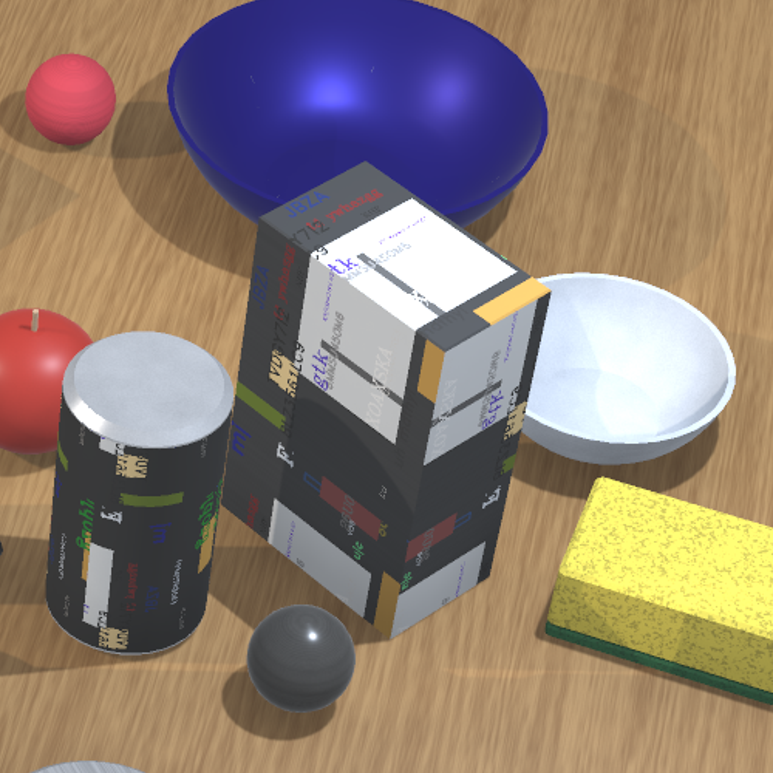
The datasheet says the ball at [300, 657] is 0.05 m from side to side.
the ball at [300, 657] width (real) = 0.05 m.
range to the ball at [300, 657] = 1.55 m.
